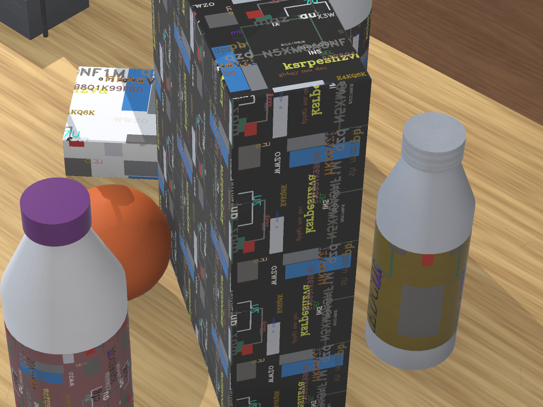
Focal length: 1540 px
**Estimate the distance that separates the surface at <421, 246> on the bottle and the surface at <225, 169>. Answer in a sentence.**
They're about 0.13 metres apart.

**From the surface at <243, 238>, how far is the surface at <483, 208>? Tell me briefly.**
approx 0.261 metres

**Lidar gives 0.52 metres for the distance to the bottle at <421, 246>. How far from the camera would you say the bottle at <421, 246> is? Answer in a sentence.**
The stated value is 0.52 metres.

